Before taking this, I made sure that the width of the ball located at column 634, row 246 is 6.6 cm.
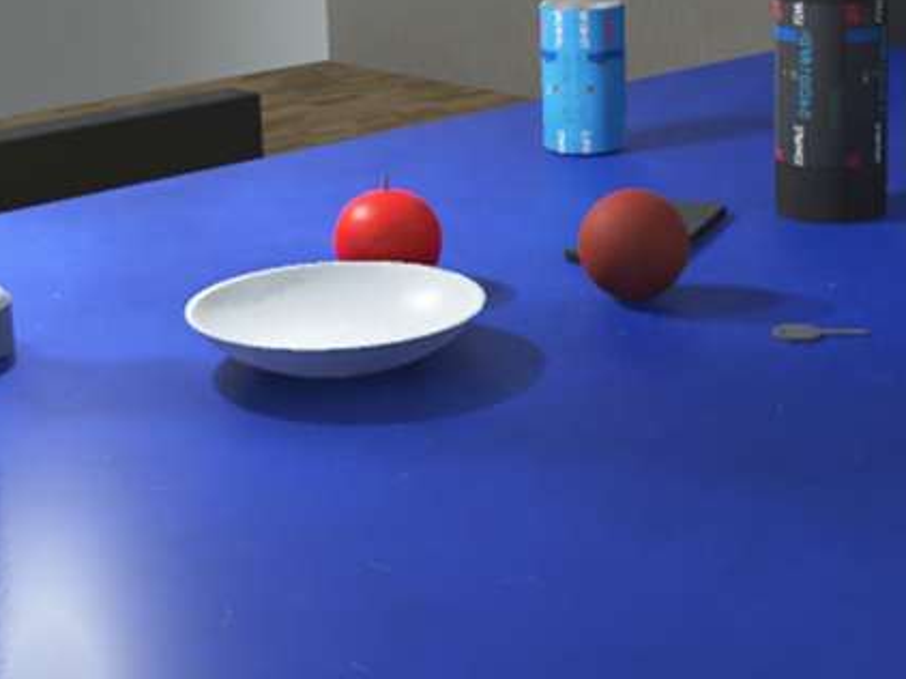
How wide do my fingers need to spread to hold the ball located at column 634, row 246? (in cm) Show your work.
Physical size = 6.6 cm (from the question)
No estimate is needed, so the answer is 6.6 cm.
